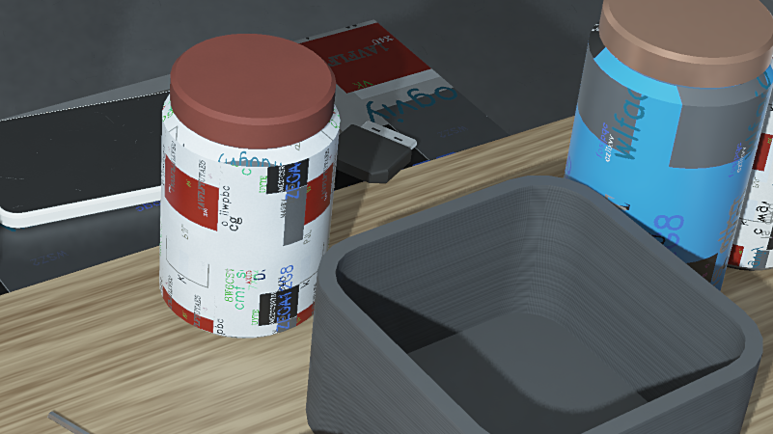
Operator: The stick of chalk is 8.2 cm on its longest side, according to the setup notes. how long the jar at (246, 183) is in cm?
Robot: close to 12.8 cm
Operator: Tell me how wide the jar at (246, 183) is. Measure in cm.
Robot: I'd say 7 cm.
